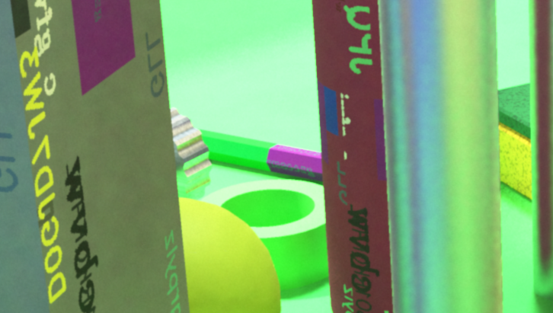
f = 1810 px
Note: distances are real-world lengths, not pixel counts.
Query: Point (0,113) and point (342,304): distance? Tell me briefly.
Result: Straight line: 19.2 cm.
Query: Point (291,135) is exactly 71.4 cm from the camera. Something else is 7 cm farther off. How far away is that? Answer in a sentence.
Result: That would be 78.4 cm.
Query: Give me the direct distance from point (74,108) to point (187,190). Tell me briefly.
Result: Straight line: 23.8 cm.
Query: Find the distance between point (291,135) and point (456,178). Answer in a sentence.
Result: I get 41.5 cm.
